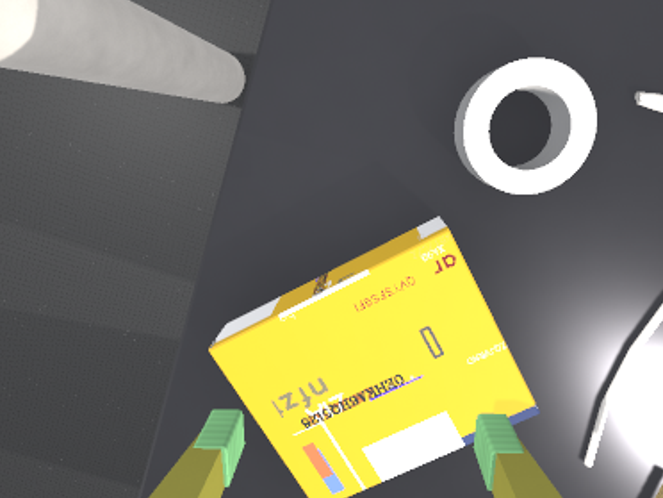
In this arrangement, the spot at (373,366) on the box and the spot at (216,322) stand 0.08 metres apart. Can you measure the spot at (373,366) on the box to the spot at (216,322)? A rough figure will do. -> 0.08 metres.
